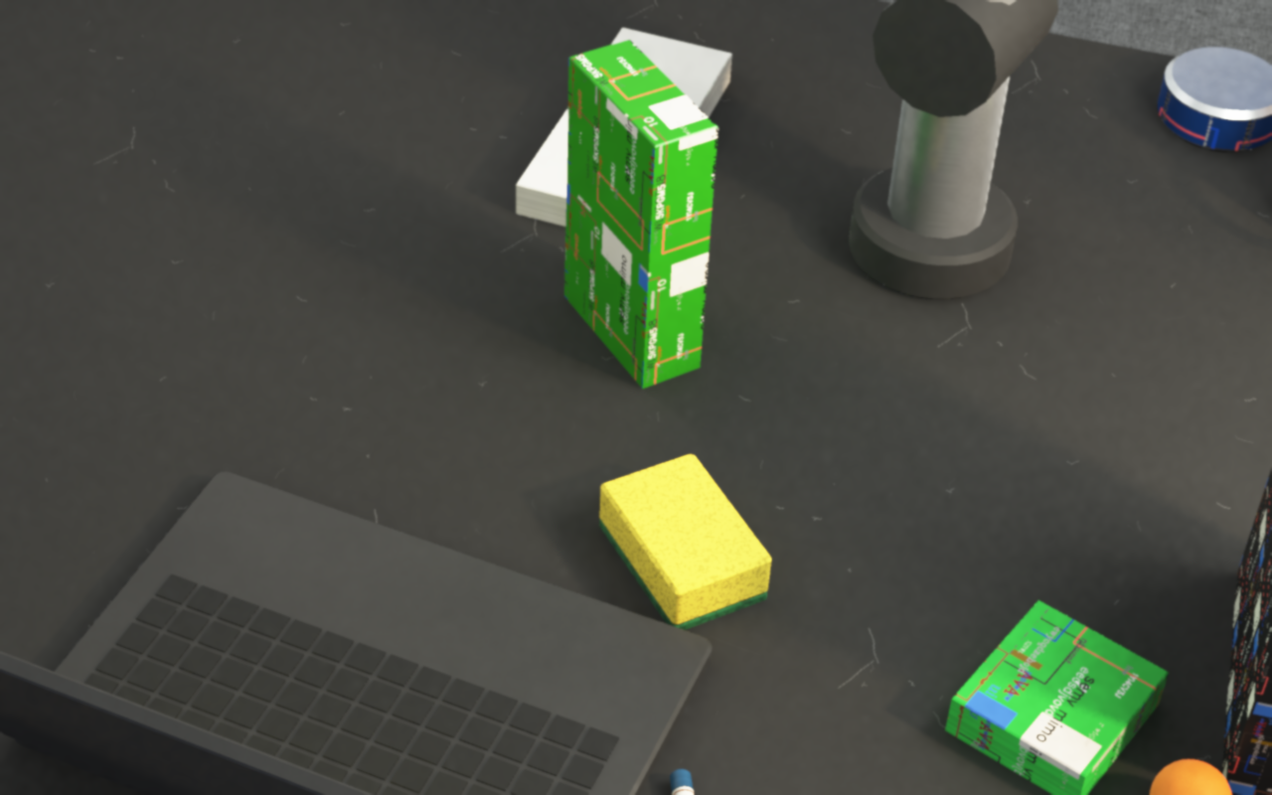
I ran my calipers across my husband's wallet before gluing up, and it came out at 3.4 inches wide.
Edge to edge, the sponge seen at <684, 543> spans 2.6 inches.
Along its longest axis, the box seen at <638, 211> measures 7.8 inches.
